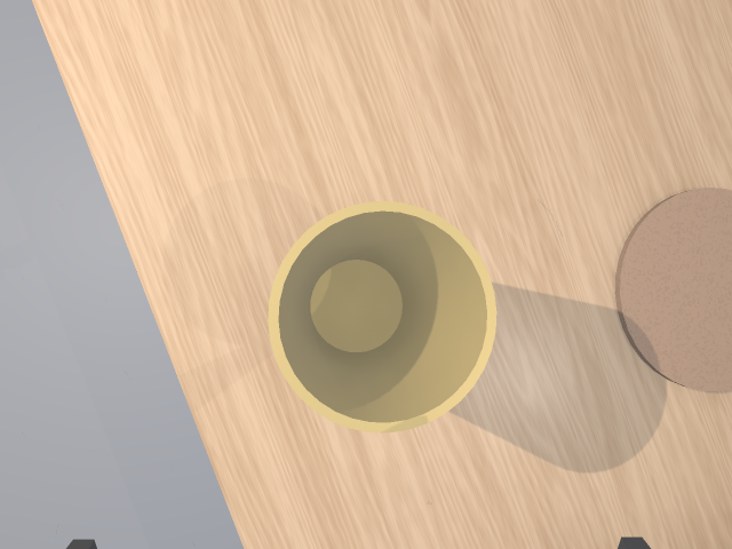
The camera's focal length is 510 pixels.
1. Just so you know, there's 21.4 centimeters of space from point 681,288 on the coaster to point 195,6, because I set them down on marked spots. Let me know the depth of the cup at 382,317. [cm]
approx. 18.7 centimeters
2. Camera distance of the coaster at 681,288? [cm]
approx. 20.2 centimeters
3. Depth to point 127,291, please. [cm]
approx. 64.5 centimeters
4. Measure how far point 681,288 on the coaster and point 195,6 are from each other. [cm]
21.4 centimeters
